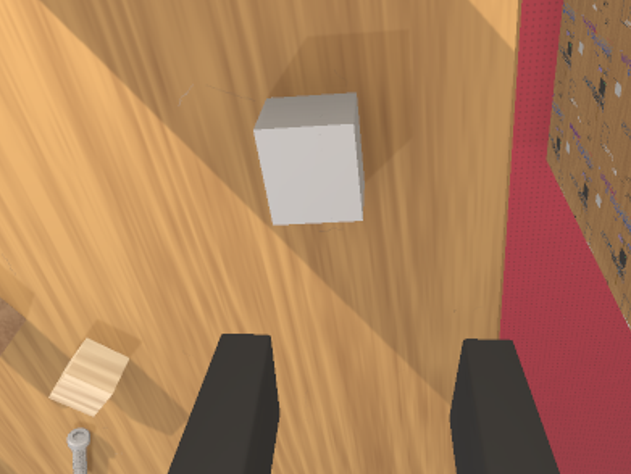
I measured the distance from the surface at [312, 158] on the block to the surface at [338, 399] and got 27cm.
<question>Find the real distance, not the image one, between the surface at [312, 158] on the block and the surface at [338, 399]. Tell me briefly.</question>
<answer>Going straight from the surface at [312, 158] on the block to the surface at [338, 399] covers 27cm.</answer>
